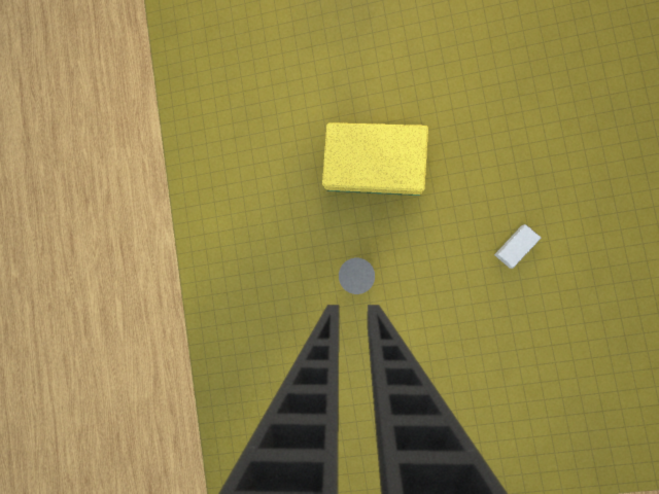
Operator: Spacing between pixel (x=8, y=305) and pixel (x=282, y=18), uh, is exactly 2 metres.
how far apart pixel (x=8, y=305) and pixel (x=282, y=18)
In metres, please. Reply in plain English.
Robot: 2 metres, as you mentioned.
